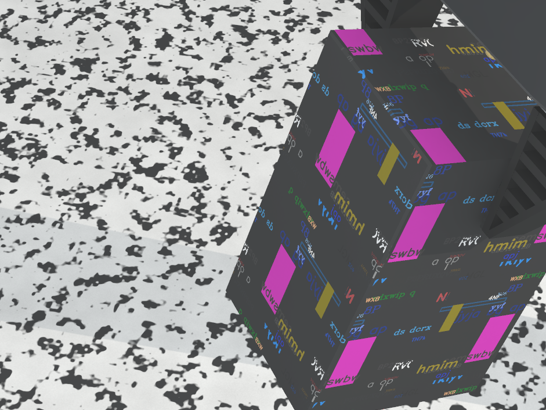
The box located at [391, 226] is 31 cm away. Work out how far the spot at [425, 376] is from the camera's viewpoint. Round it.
The depth is 36 cm.
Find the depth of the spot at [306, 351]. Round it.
The camera is 34 cm from the spot at [306, 351].
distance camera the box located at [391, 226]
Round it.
Using the given value, 31 cm.
